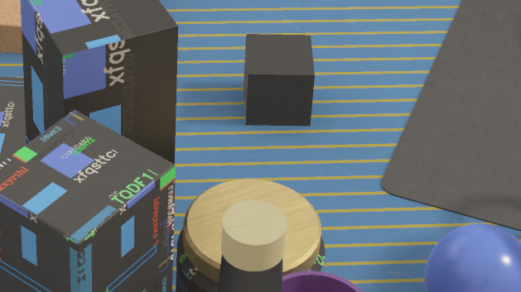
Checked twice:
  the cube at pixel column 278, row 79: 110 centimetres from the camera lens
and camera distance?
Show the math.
Distance from the camera ≈ 110.0 cm (given)
No estimate is needed, so the answer is 110.0 cm.
